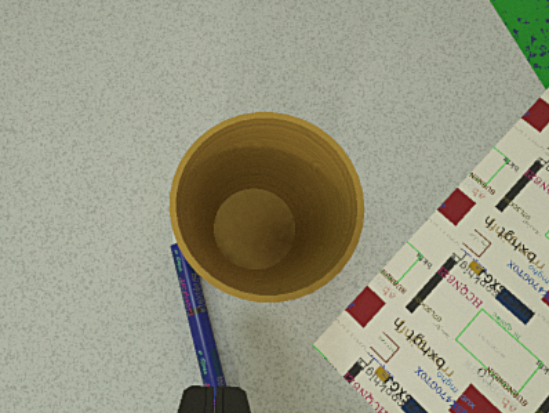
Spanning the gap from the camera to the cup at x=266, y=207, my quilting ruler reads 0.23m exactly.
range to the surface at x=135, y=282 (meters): 0.216
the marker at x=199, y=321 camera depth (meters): 0.206
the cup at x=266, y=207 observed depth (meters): 0.23
